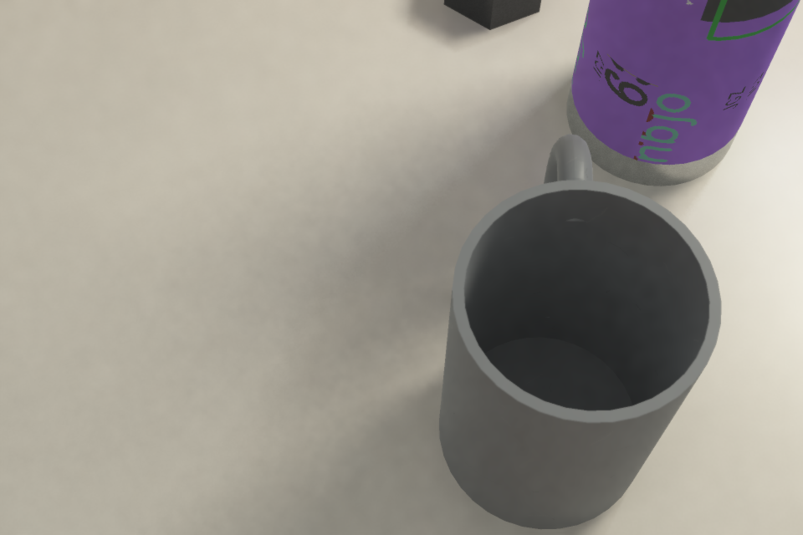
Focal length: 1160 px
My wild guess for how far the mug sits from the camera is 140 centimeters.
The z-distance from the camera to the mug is 39 centimeters.
